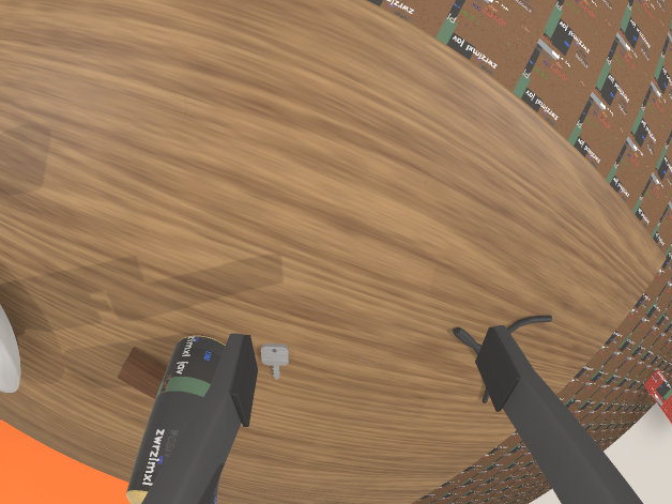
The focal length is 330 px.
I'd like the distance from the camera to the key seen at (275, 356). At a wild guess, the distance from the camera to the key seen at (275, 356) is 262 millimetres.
245 millimetres
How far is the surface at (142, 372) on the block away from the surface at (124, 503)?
484 millimetres
